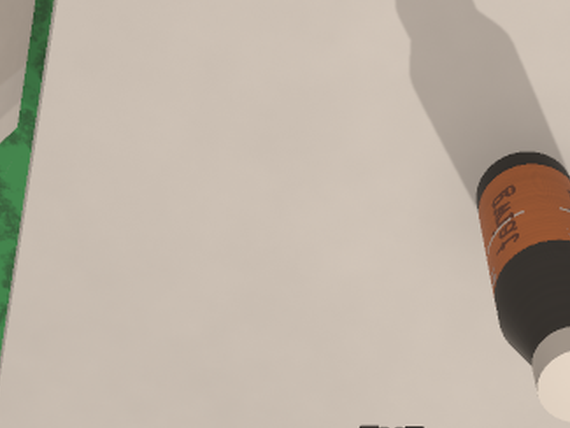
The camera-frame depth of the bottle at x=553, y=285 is 313 mm.
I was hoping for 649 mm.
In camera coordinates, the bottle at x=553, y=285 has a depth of 313 mm.
